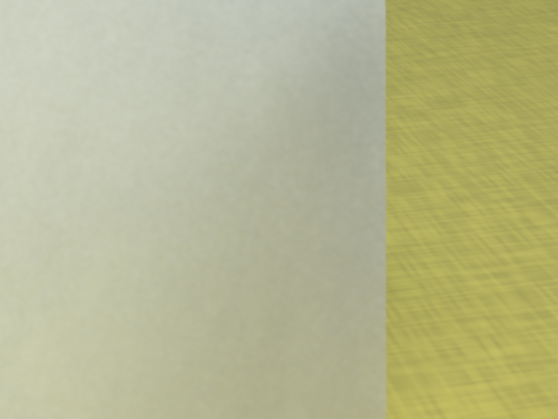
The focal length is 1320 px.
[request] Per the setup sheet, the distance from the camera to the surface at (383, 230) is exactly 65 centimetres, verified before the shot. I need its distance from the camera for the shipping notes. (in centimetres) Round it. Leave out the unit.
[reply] 65
